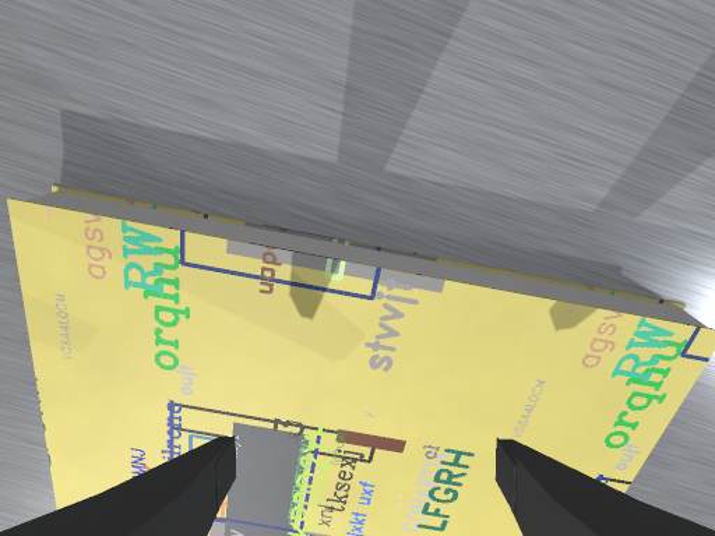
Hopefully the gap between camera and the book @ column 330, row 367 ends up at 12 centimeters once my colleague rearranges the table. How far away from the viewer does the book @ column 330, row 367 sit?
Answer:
around 15 centimeters
